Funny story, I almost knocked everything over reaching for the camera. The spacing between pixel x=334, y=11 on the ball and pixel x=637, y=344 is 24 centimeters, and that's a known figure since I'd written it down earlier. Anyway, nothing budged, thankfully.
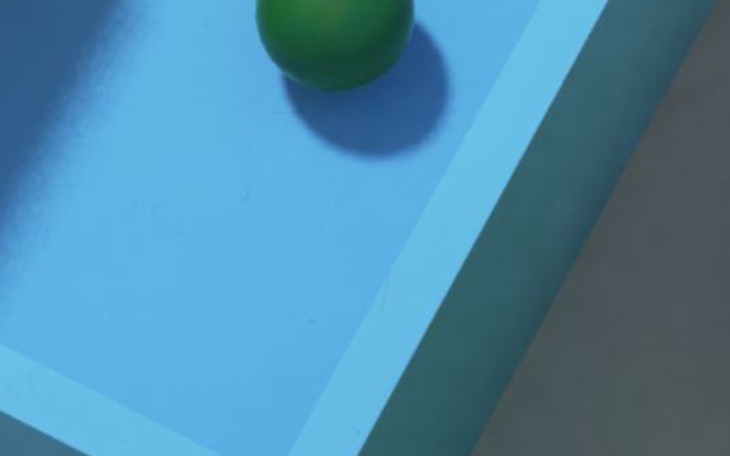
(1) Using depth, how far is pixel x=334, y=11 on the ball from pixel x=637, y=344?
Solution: 24 centimeters.
